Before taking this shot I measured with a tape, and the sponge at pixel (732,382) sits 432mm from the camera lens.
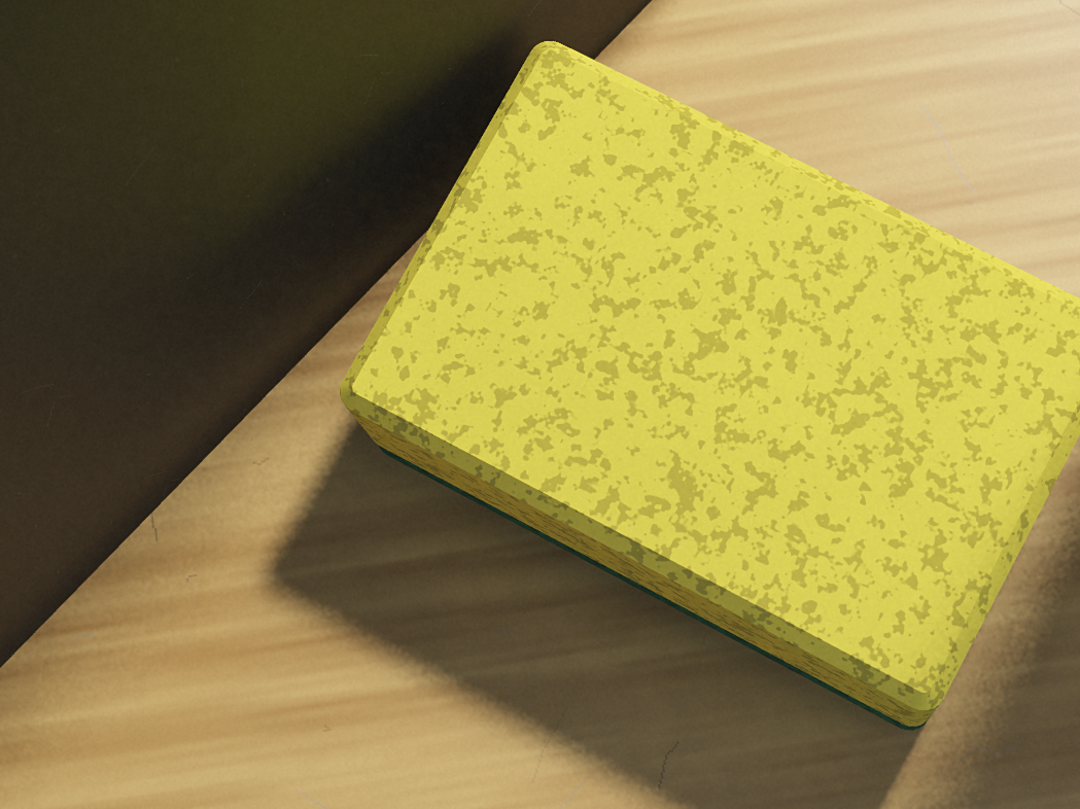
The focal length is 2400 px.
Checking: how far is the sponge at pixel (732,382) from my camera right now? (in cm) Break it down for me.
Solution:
Distance = 43.2 cm (your figure)
No estimate is needed, so the answer is 43.2 cm.
